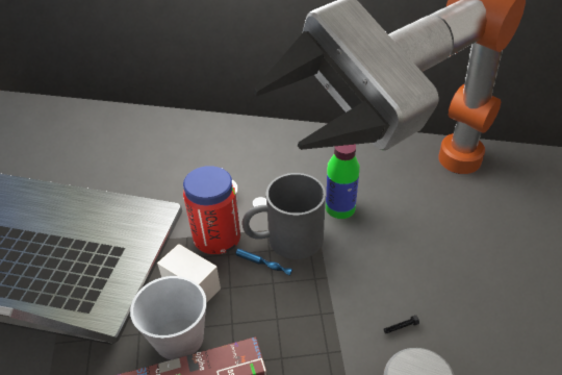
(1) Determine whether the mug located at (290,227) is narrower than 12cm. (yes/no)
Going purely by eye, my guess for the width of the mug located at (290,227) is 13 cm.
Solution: Yes.
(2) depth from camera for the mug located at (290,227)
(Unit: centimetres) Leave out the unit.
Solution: 75.1
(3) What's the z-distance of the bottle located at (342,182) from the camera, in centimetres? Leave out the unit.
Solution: 79.9
